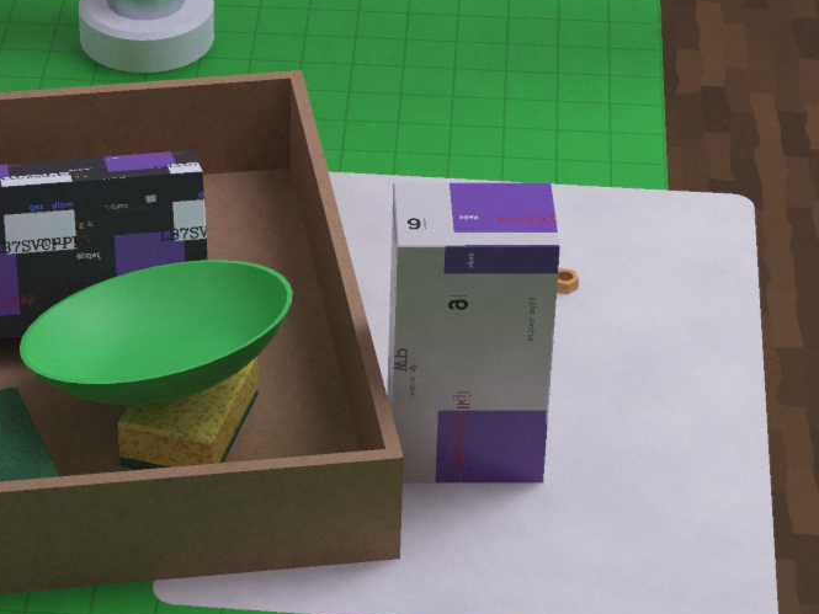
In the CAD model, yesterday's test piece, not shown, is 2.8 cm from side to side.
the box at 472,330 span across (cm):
9
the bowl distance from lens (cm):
175
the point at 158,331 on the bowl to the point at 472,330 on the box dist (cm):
22
